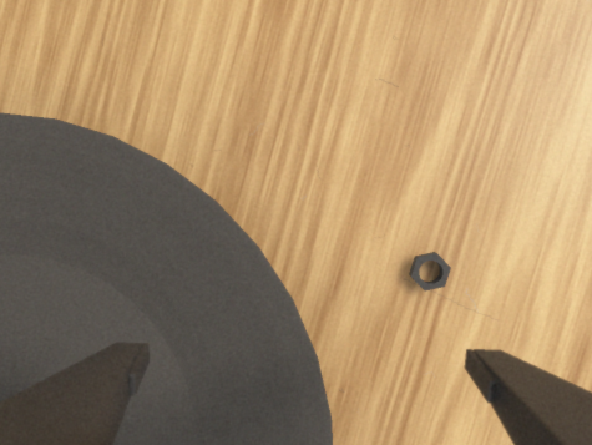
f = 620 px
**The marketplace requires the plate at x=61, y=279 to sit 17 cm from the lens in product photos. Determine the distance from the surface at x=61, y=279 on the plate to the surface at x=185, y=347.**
About 5.6 cm.

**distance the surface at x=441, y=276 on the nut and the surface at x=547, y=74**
About 8.4 cm.

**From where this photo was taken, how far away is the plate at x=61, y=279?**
About 24 cm.

